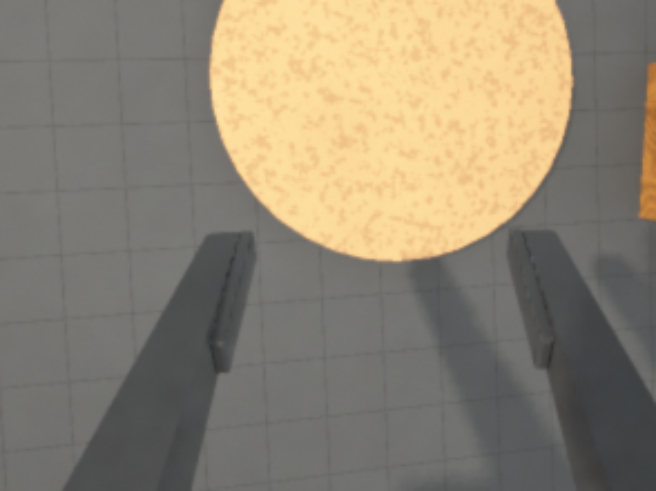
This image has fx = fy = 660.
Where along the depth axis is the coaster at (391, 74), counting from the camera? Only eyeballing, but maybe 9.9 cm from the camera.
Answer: ~17.2 cm
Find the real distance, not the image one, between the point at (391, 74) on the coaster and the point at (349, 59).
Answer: ~1.2 cm
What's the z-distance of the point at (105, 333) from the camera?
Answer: ~18 cm
